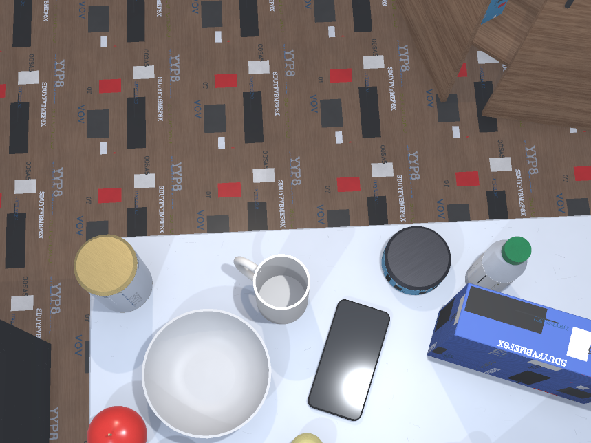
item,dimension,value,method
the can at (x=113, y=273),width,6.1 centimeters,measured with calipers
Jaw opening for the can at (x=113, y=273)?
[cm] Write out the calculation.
Real size ~ 6.1 cm (from the question)
So the width is 6.1 cm.
